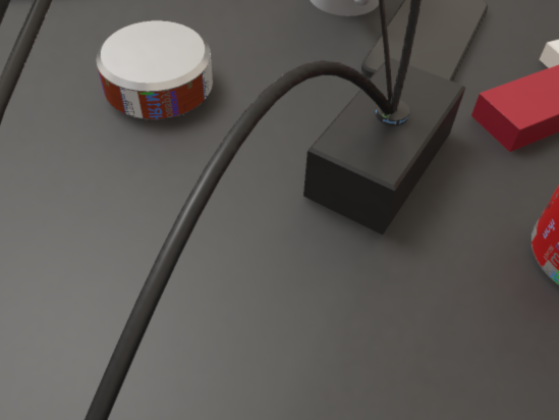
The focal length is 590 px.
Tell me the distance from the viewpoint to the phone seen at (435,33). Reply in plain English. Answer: Roughly 0.519 metres.
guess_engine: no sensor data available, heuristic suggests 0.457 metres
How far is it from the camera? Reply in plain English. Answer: Depth: 0.519 metres.
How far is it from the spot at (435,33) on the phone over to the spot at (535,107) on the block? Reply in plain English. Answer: Looks like 0.126 metres.
